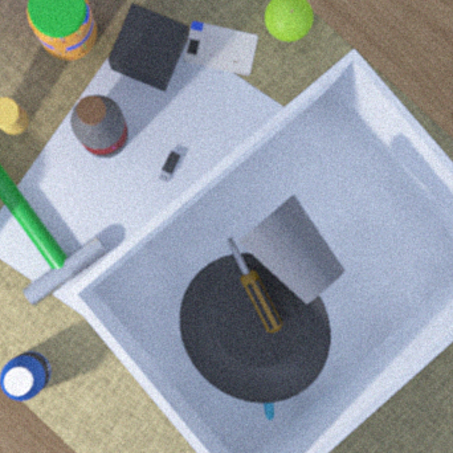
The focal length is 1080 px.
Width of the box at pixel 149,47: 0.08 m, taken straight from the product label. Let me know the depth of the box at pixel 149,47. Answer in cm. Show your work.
Physical size = 8.0 cm (from the question)
Opposite edges: (119, 35), (177, 59)
Size in the image = √((177 − 119)² + (59 − 35)²) = 63 px
Distance = focal length × physical size / size in the image = 1080 × 8.0 / 63 = 137.1 cm
